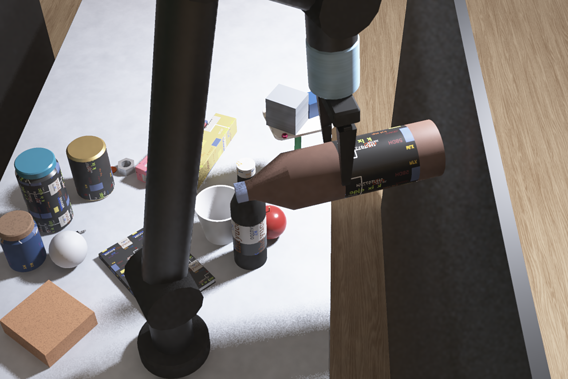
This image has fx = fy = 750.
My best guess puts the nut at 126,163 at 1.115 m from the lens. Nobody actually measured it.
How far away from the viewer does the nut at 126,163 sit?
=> Looks like 1.527 m.
